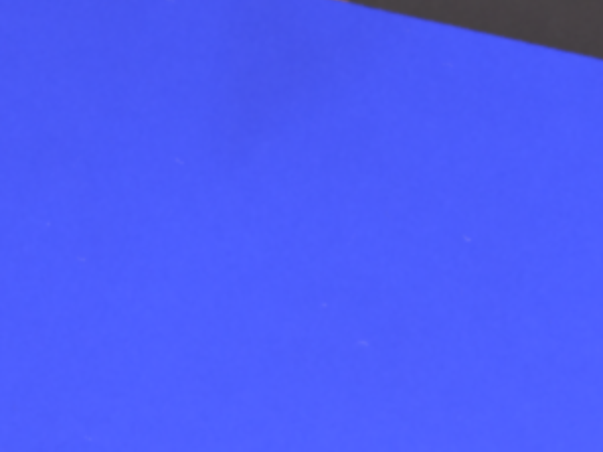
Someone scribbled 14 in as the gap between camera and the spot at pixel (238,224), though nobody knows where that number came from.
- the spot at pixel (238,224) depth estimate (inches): 7.6
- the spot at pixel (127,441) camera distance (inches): 7.2
